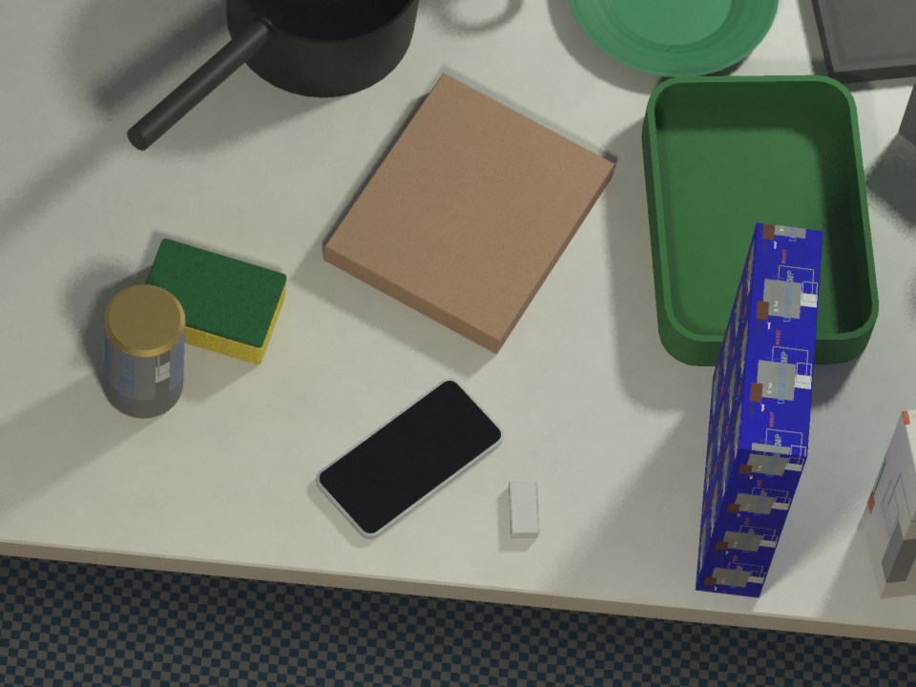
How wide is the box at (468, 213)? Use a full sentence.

The span of the box at (468, 213) from edge to edge is 0.6 feet.

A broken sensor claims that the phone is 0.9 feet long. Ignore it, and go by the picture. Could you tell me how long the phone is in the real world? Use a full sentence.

The overall length of the phone works out to 0.5 feet.

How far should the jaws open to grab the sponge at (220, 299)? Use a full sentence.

The span of the sponge at (220, 299) from edge to edge is 0.3 feet.

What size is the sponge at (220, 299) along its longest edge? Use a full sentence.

The overall length of the sponge at (220, 299) works out to 0.4 feet.

